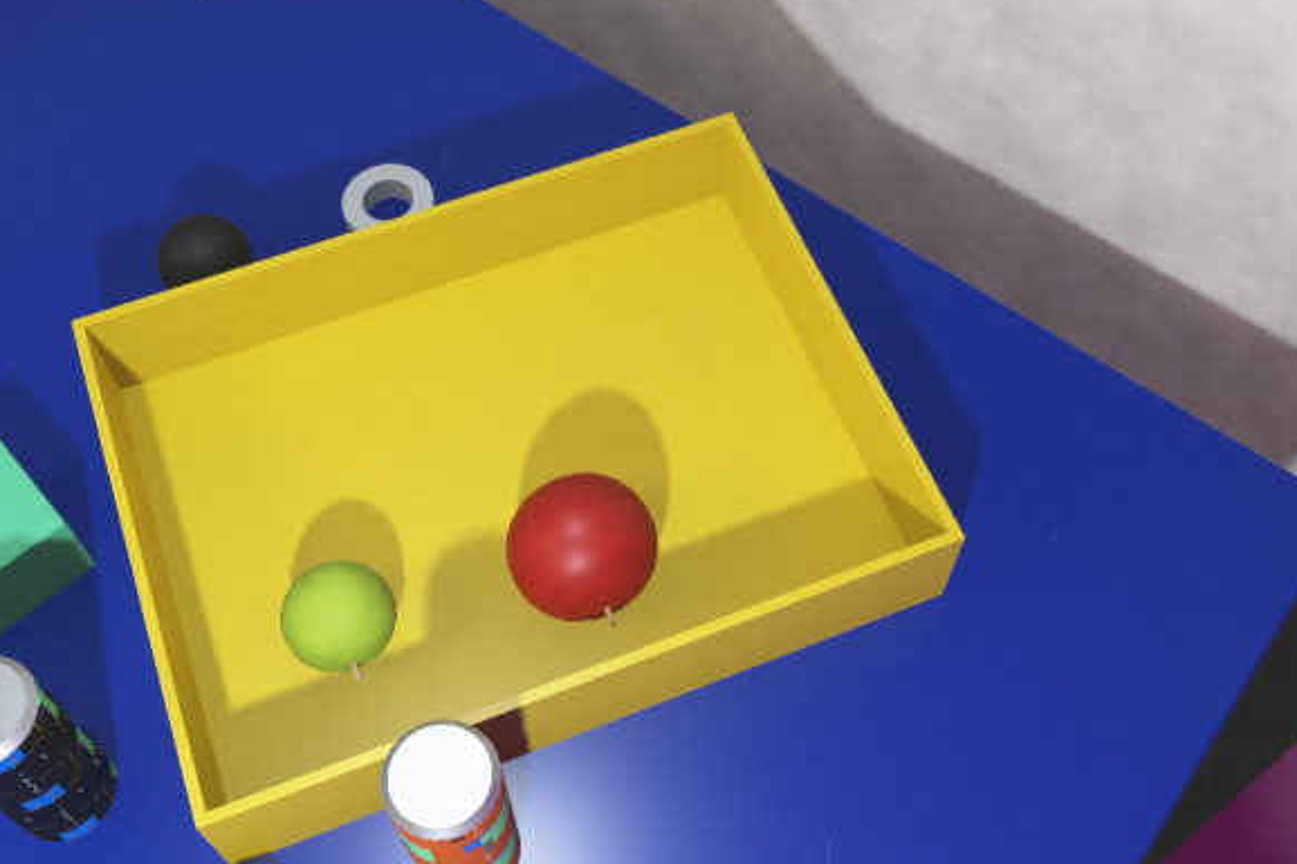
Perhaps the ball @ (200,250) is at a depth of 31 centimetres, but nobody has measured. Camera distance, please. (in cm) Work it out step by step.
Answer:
Physical size ≈ 5.1 cm
Edge pixels: (157, 260), (240, 233)
Size in pixels = √((240 − 157)² + (260 − 233)²) = 87 px
Focal length ≈ 1600 px
Distance = focal length × physical size / size in pixels = 1600 × 5.1 / 87 = 93.8 cm
